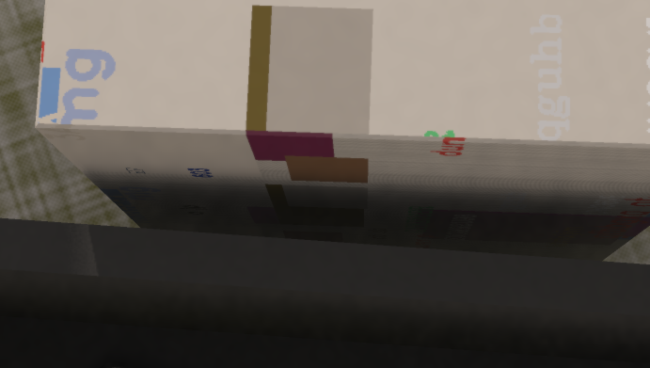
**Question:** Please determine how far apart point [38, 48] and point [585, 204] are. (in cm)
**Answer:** 24.2cm

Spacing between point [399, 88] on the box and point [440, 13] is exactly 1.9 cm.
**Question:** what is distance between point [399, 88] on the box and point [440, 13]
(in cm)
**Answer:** 1.9cm

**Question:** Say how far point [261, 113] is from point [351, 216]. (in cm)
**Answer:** 10.9cm

